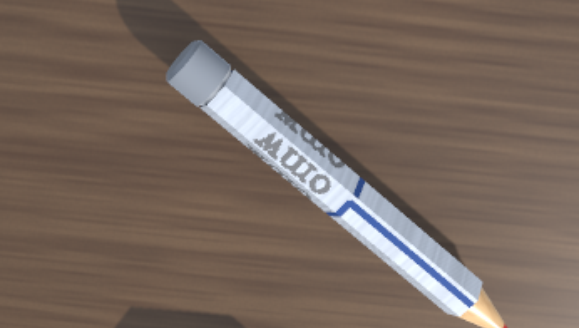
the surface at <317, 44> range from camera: 199 mm.
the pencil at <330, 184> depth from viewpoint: 200 mm.
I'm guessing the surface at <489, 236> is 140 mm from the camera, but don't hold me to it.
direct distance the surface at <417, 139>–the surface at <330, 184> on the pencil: 22 mm.
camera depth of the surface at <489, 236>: 216 mm.
